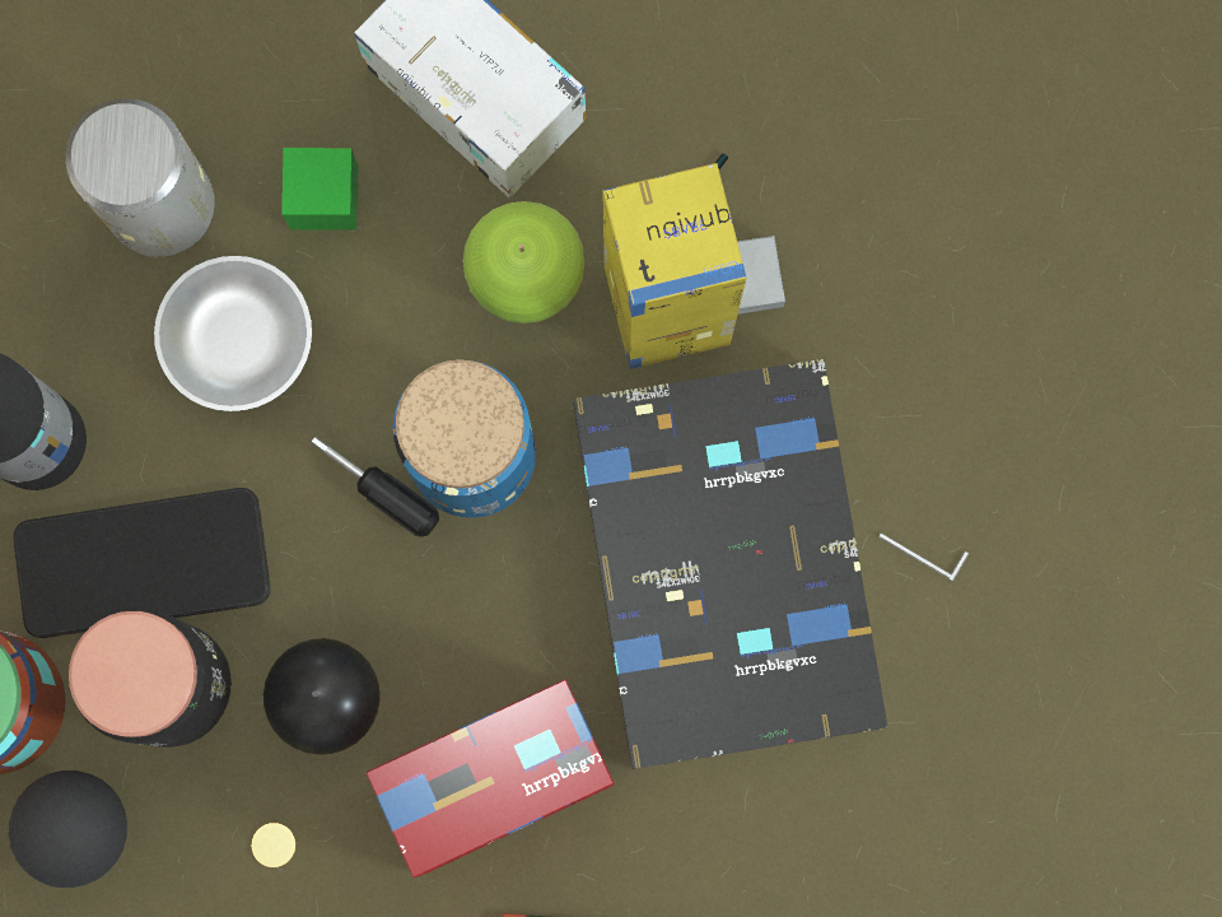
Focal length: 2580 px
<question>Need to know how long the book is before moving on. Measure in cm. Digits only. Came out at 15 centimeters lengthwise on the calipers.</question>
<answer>15</answer>
